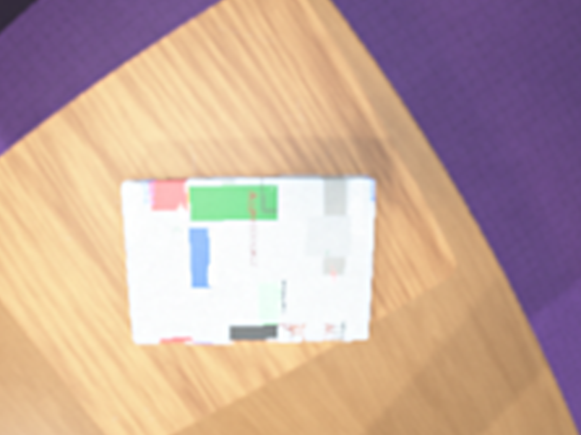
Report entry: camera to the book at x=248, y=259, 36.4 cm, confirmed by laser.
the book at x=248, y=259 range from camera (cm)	36.4
